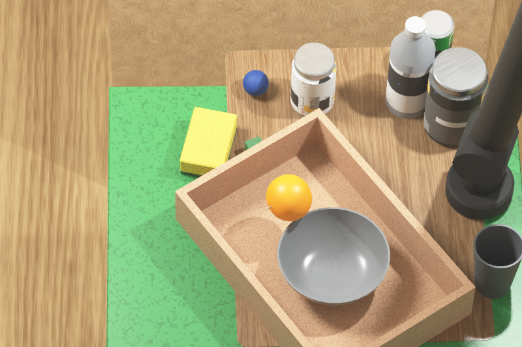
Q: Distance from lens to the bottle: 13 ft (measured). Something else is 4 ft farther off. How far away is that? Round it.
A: 17 ft.
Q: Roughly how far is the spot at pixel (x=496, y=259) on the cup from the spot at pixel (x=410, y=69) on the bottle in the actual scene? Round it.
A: 1 ft.
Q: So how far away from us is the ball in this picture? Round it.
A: 13 ft.
